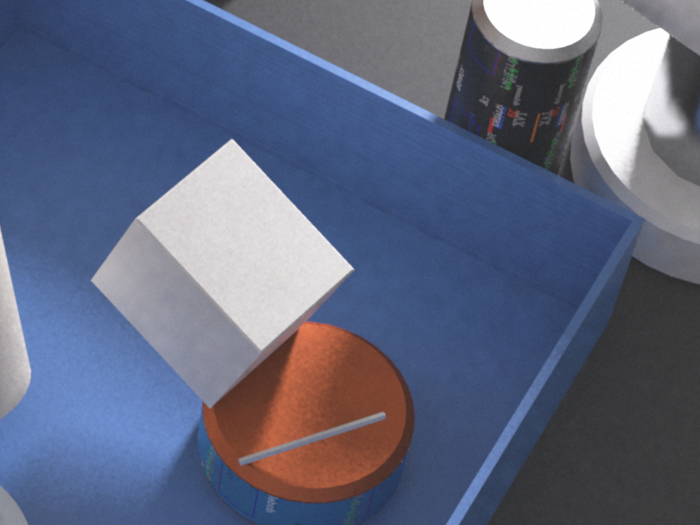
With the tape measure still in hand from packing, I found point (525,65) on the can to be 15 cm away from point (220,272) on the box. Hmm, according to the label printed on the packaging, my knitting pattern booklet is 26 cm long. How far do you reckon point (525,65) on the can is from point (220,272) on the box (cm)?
15 cm.
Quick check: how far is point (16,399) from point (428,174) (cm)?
~20.1 cm.
